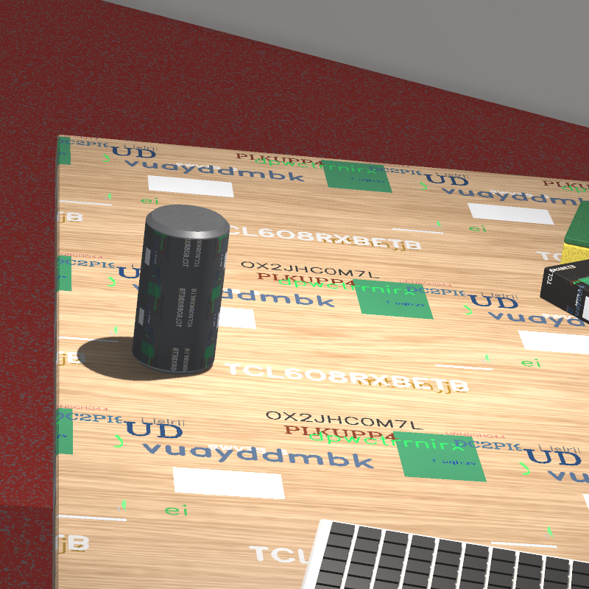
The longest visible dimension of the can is 13 cm.
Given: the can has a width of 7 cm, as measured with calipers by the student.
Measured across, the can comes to 7 cm.
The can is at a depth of 218 cm.
